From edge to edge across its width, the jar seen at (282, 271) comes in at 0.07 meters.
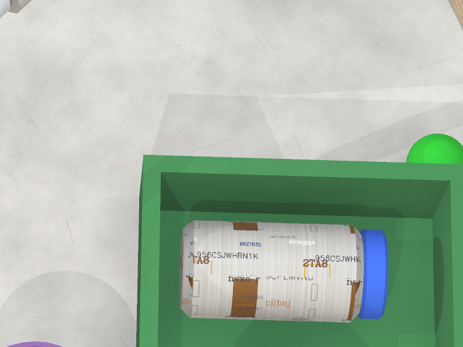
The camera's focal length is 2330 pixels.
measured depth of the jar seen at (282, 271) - 1.66 meters
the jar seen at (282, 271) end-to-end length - 0.15 meters
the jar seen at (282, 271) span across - 0.07 meters
